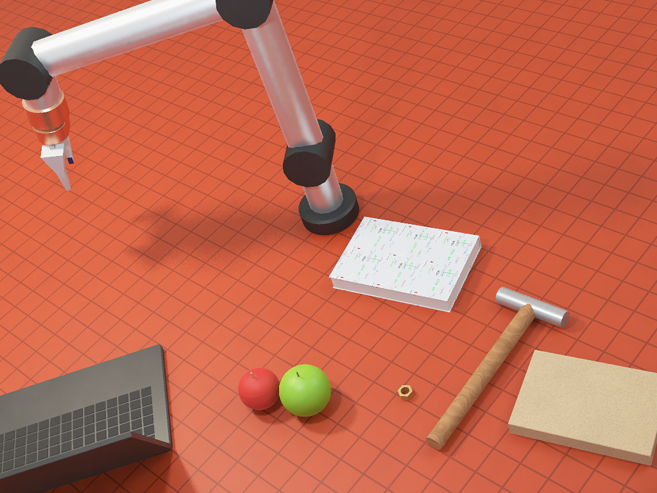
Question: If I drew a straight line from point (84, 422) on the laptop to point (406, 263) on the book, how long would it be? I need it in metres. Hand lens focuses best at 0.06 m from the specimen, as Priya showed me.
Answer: 0.57

